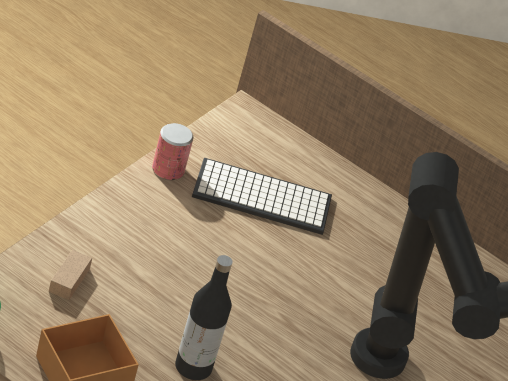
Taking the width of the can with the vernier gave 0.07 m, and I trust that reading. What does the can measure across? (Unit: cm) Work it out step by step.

Real span ≈ 7.0 cm (as stated)
There's nothing to calculate: the width is 7.0 cm.
